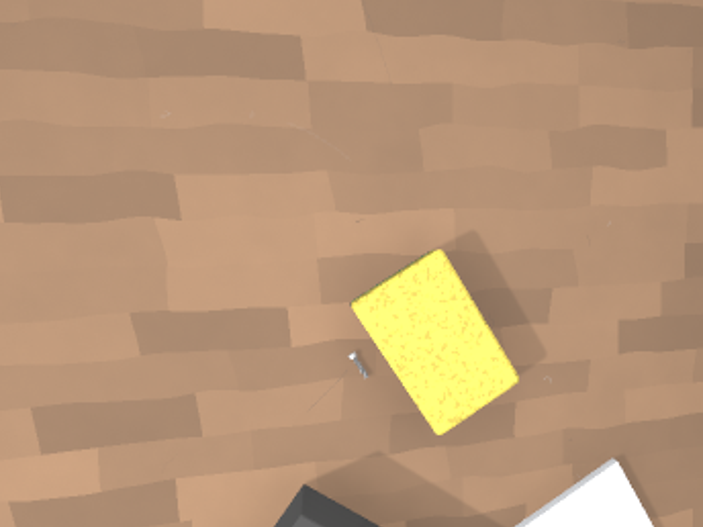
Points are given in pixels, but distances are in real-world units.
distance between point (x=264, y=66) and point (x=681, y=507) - 40.4 cm
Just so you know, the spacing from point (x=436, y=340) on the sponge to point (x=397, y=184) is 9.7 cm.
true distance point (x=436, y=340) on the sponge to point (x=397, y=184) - 9.7 cm
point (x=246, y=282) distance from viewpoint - 35 cm
